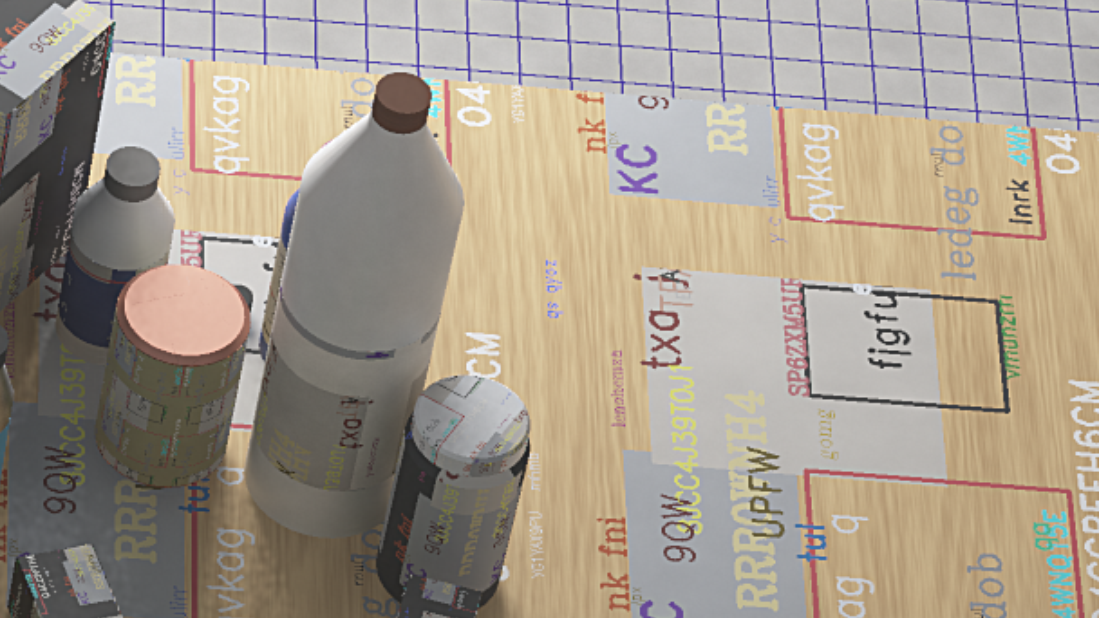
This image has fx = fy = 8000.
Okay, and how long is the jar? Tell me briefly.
That's around 12 cm.
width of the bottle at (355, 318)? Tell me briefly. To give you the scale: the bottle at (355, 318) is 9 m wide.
It looks closer to 9 cm, so I'd double-check that 9 m.
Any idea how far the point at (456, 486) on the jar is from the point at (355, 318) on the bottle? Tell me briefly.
roughly 11 cm
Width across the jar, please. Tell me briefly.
7 cm, roughly.
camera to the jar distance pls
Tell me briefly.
It's 429 cm away.
